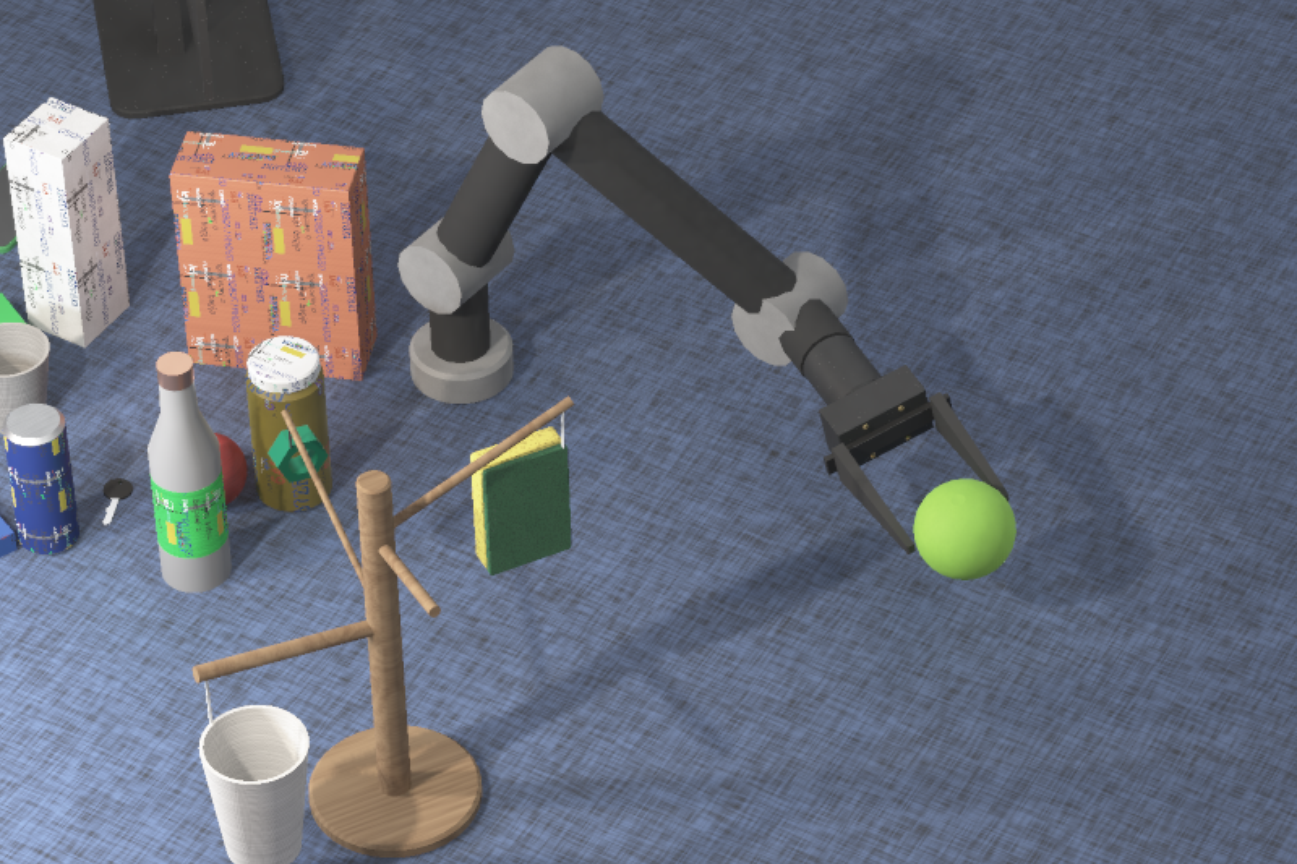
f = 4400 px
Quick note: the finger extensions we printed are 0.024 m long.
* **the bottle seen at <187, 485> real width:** 0.06 m.
